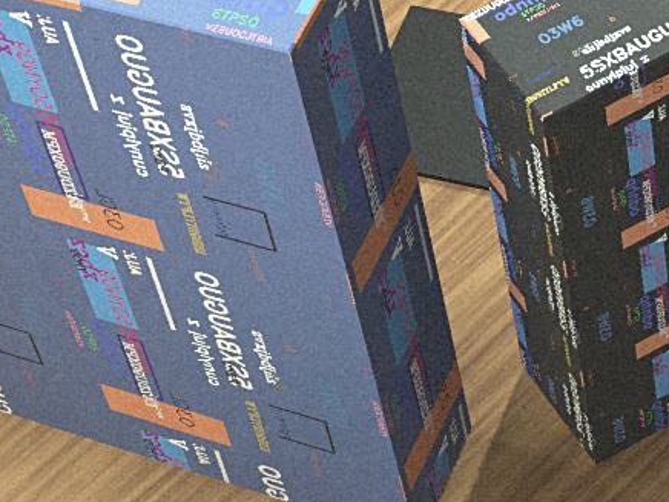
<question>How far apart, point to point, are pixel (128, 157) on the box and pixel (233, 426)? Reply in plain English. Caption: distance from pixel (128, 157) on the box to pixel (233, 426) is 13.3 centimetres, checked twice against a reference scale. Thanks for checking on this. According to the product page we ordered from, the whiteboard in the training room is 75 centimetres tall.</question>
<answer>It comes to 13.3 centimetres.</answer>
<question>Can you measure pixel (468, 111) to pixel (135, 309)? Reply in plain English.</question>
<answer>Straight line: 19 centimetres.</answer>
